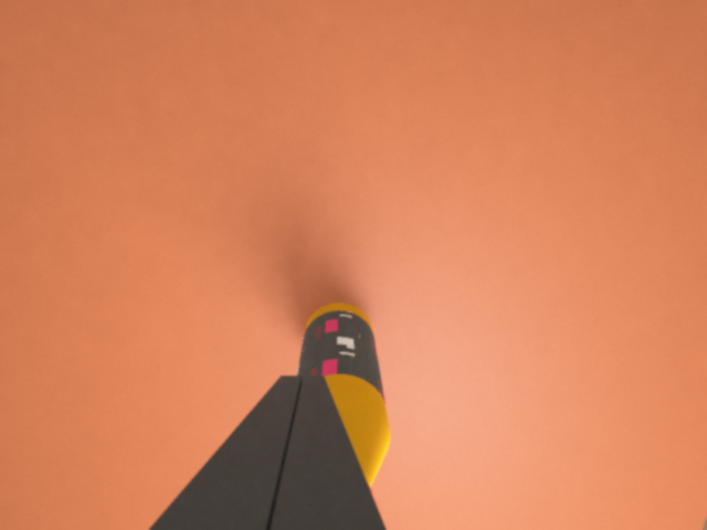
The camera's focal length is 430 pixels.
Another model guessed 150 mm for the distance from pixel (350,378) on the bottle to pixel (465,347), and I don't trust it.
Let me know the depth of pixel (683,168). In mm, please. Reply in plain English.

Estimated at 306 mm.

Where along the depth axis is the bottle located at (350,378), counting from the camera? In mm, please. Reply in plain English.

The camera is 228 mm from the bottle located at (350,378).

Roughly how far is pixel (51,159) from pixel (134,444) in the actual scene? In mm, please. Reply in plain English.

231 mm or so.

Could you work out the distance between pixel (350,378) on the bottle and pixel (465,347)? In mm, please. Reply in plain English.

They're about 145 mm apart.

